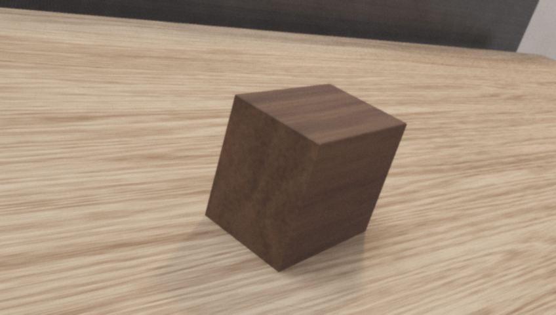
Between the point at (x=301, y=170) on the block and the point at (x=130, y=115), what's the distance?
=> Roughly 6.9in.
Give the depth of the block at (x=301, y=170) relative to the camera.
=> Roughly 10.4in.
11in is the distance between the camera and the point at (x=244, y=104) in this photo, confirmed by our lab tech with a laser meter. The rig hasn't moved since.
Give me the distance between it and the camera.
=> 11in.
